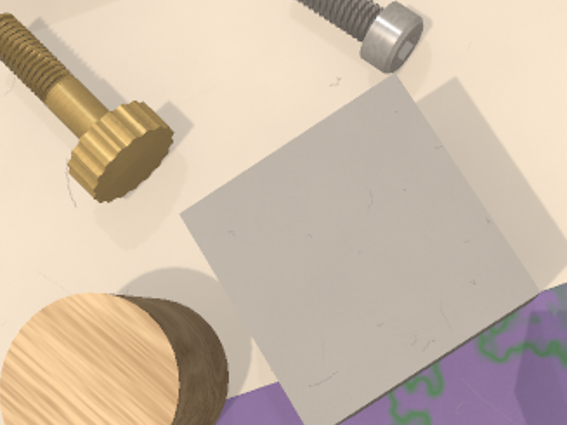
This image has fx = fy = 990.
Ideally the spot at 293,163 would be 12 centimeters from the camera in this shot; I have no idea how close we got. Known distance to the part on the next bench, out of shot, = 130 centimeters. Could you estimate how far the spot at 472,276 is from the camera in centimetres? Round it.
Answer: 21 centimeters
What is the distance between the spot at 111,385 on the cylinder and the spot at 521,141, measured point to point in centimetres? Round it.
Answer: 13 centimeters
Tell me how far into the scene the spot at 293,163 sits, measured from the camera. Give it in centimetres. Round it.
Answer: 22 centimeters
